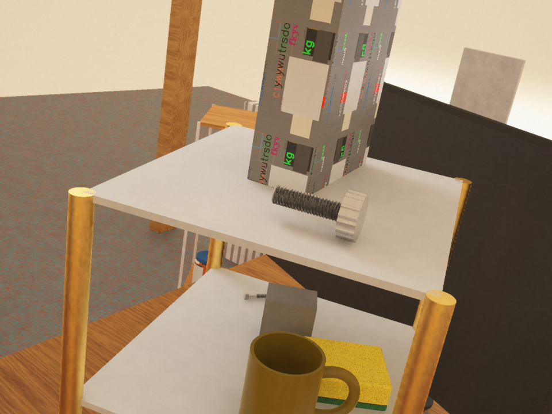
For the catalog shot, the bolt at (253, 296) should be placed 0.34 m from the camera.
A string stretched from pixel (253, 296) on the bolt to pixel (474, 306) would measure 0.275 m.
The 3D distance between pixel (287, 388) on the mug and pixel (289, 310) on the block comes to 0.158 m.
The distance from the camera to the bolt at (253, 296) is 0.755 m.
